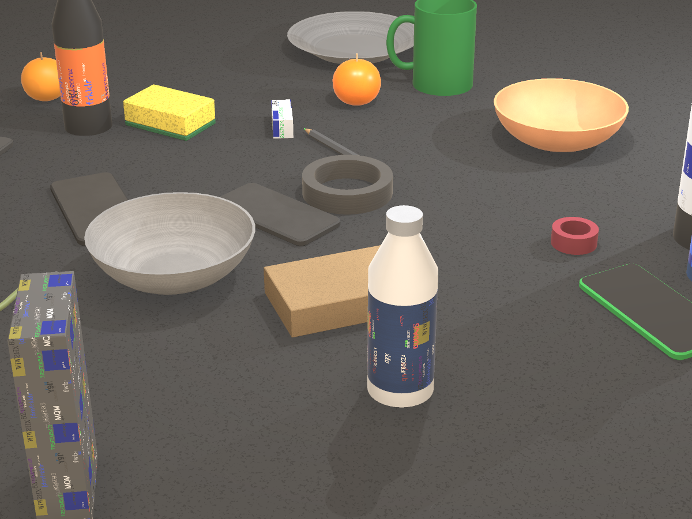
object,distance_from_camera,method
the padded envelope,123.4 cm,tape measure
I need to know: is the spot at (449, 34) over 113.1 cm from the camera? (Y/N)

Y

